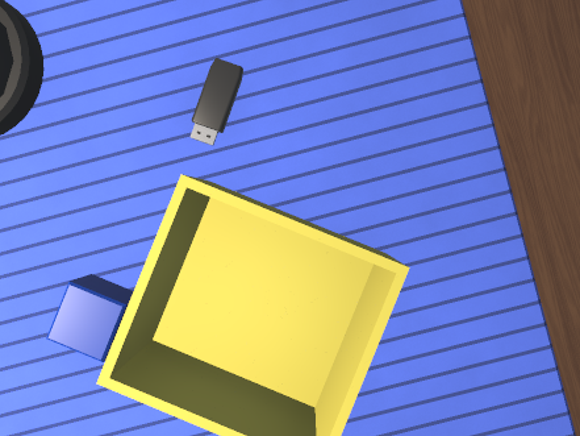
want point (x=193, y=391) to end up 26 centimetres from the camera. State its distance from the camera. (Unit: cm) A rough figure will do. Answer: 28 centimetres.
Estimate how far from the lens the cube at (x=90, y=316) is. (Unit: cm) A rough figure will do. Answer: 30 centimetres.
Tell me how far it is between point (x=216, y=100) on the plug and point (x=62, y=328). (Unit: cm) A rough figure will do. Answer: 15 centimetres.
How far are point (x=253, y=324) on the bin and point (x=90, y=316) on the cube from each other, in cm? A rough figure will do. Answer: 9 centimetres.
